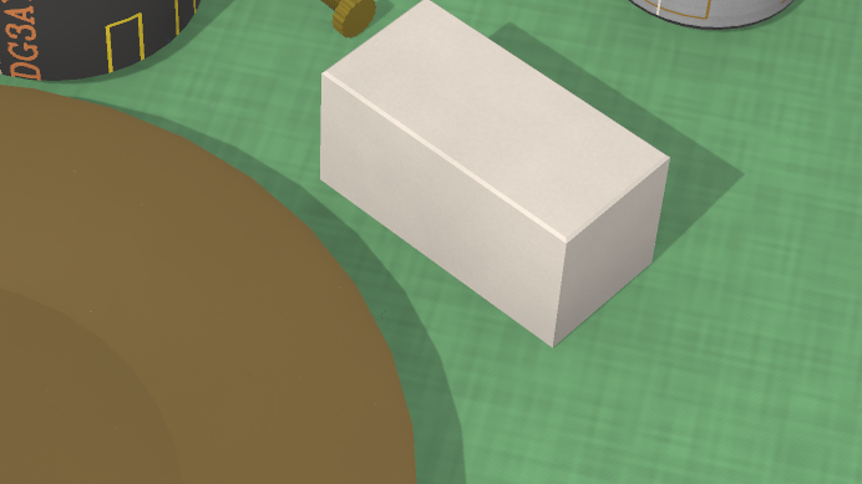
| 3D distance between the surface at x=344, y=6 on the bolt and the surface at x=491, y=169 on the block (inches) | 3.6 |
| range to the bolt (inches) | 24 |
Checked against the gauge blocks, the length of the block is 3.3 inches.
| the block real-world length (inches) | 3.3 |
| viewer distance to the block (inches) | 20.9 |
